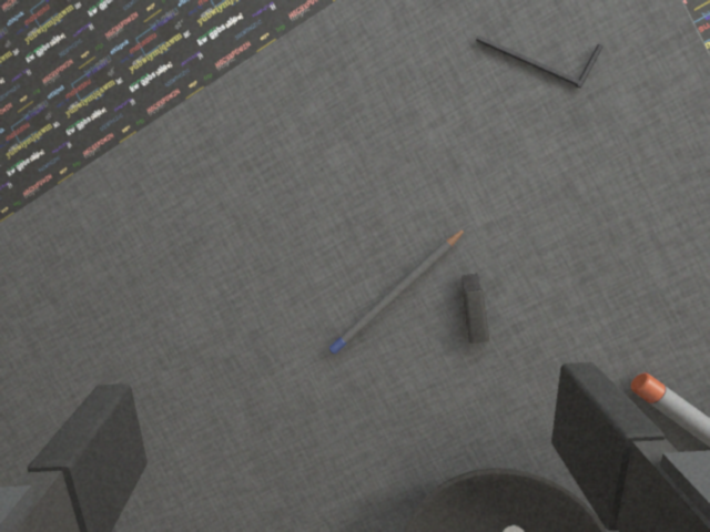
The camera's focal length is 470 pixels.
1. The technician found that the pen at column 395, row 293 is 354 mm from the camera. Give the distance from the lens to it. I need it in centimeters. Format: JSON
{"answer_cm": 35.4}
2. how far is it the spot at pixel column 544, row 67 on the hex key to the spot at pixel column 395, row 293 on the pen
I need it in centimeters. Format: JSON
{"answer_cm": 19}
